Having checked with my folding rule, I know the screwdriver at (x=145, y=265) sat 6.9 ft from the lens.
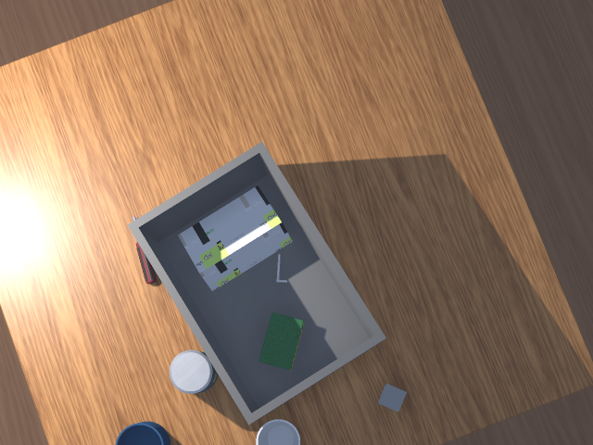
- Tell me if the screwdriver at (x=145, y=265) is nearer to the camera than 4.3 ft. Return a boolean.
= false
